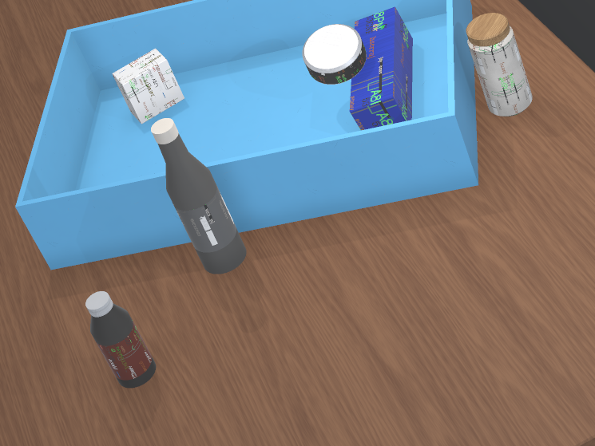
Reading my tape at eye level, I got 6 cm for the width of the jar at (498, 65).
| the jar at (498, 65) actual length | 15 cm |
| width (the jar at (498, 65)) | 6 cm |
